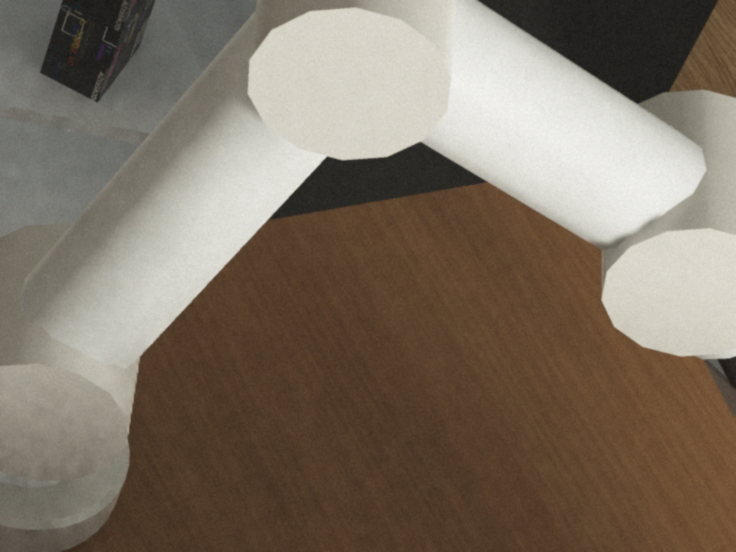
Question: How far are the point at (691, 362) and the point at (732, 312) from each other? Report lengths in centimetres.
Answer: 41

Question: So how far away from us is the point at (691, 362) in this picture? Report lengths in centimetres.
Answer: 198

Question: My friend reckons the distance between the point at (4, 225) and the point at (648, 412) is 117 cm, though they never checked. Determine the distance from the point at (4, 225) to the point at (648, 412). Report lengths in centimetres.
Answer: 108

